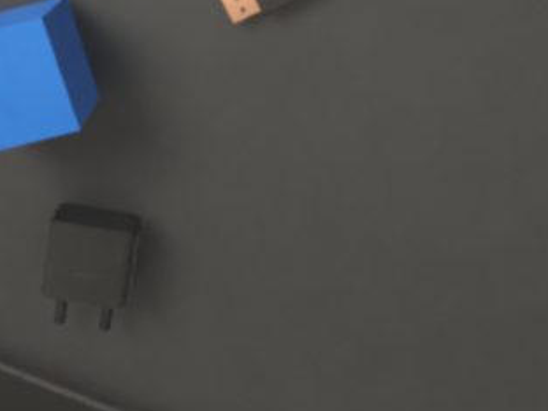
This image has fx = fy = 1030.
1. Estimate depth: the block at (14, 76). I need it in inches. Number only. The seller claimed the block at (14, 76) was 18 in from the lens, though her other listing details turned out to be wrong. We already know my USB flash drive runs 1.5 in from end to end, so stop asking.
14.5
